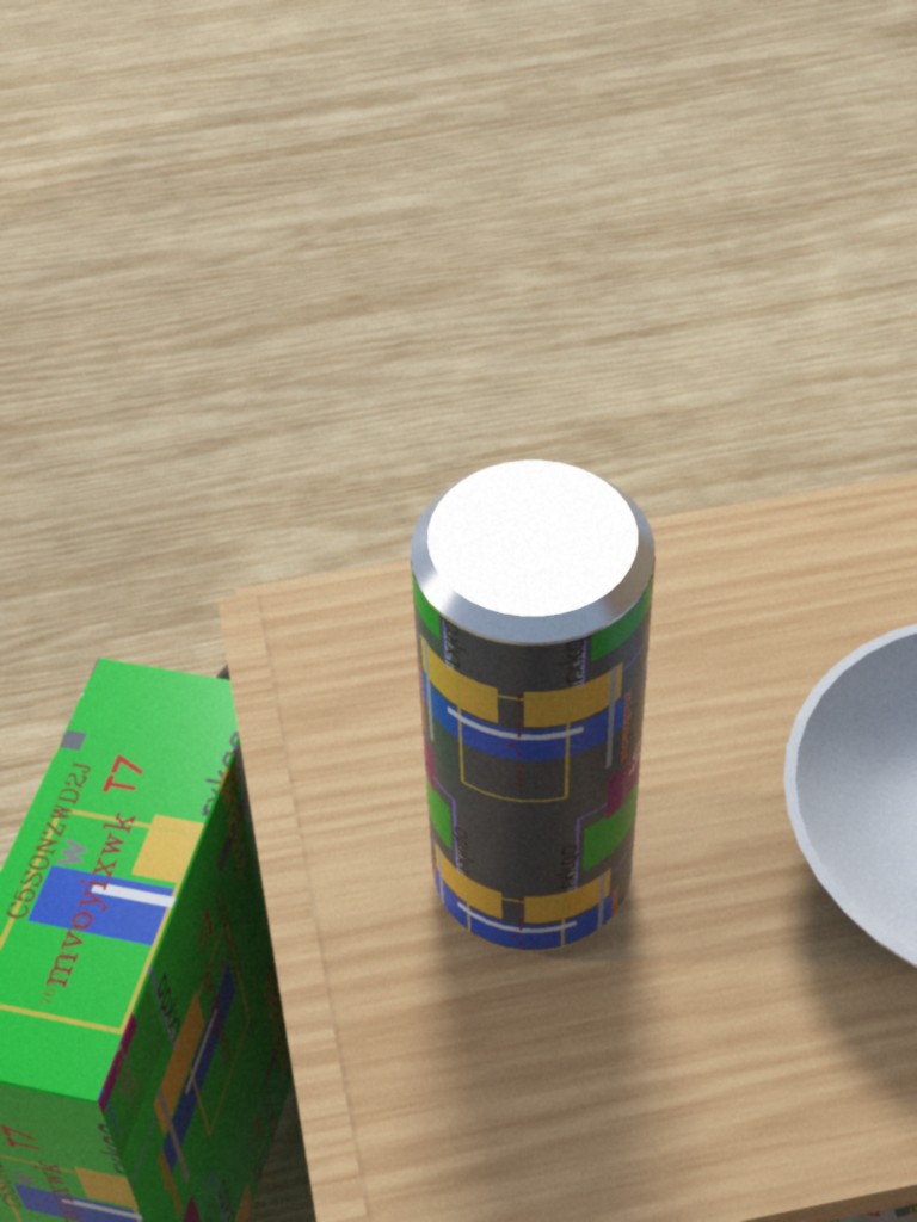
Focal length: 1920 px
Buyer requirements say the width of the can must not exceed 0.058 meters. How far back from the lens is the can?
About 0.414 meters

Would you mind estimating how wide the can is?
About 0.051 meters

